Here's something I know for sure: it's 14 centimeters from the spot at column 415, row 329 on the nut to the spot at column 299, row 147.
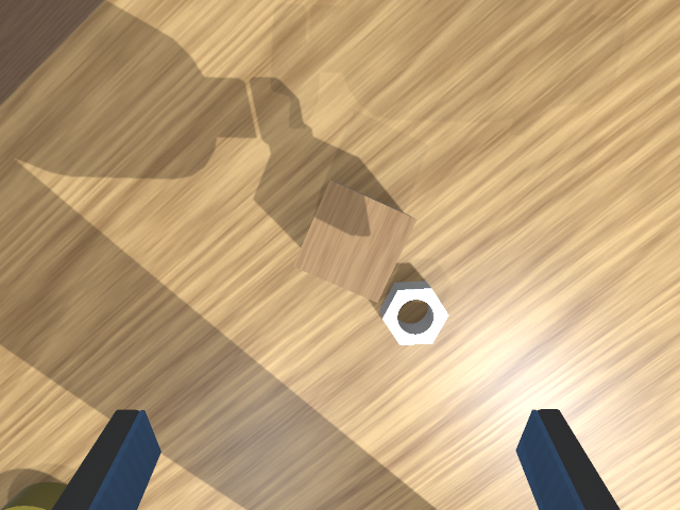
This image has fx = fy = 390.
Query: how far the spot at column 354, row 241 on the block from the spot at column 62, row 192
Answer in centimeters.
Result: 19.5 cm
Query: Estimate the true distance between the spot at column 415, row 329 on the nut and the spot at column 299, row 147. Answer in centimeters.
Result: 14 cm
